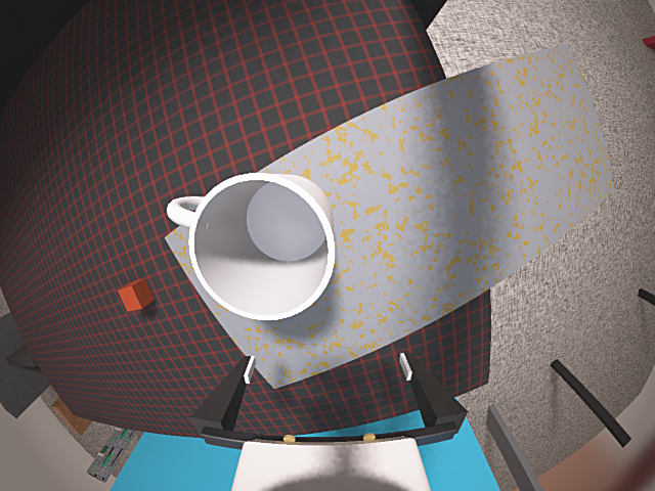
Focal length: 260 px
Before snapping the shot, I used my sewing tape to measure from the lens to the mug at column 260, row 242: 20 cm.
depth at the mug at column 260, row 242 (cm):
20
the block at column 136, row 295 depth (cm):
19.7
